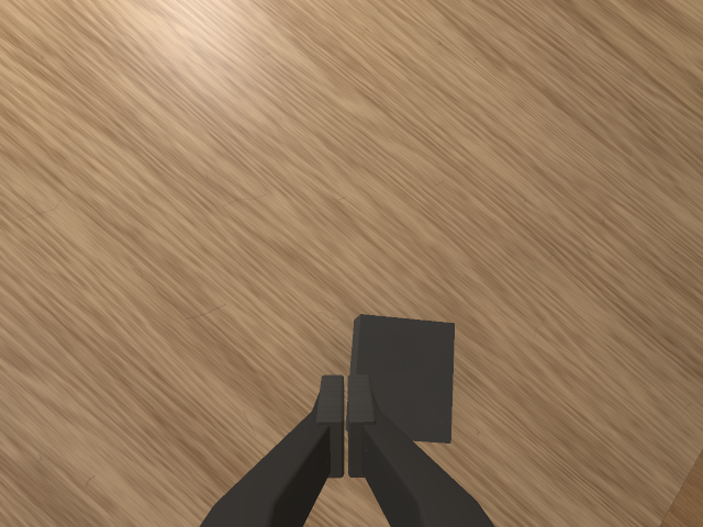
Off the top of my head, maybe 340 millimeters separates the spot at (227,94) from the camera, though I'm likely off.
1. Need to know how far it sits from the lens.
323 millimeters.
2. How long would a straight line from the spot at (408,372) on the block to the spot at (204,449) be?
127 millimeters.
